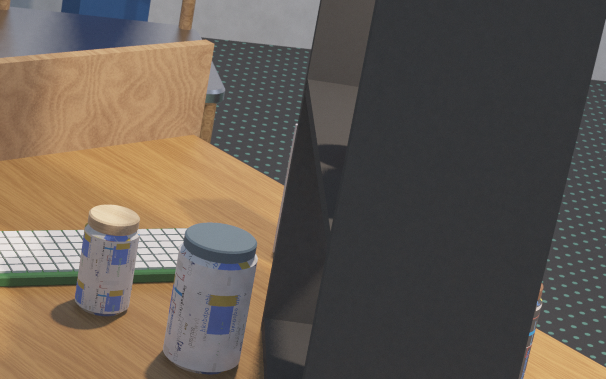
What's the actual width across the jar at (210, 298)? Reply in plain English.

About 0.09 meters.

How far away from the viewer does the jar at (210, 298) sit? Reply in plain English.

Approximately 1.91 meters.

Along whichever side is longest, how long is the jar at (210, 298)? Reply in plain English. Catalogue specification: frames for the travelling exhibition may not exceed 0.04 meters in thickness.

That's around 0.17 meters.

